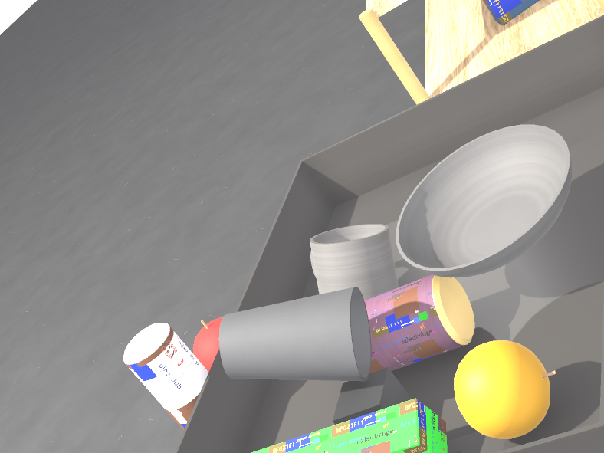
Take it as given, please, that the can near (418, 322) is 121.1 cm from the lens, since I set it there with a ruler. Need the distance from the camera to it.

121.1 cm

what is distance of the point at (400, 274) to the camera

145.4 cm

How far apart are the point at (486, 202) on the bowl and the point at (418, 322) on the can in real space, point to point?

17.8 cm

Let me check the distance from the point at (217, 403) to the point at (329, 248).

21.9 cm

